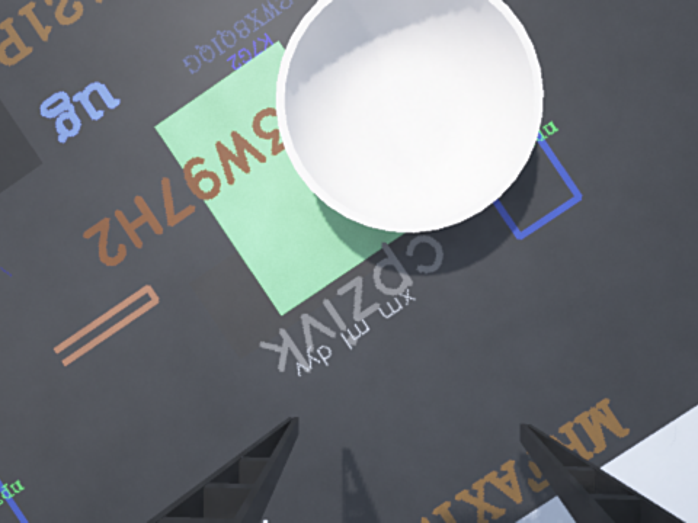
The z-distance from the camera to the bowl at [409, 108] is 16.9 cm.
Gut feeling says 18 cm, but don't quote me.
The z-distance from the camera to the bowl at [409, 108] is 16.9 cm.
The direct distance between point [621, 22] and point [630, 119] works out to 4.2 cm.
